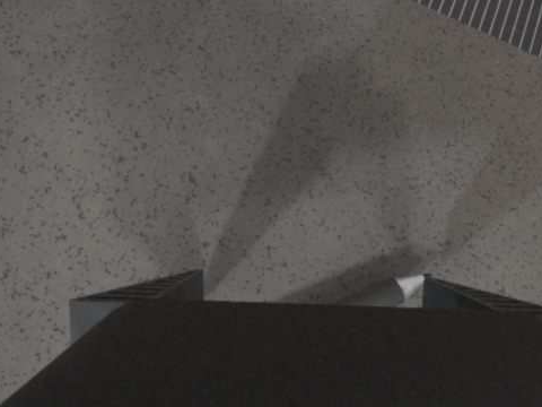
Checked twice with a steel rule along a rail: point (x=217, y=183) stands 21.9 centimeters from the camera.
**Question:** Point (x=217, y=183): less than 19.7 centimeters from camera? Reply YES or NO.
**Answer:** NO.

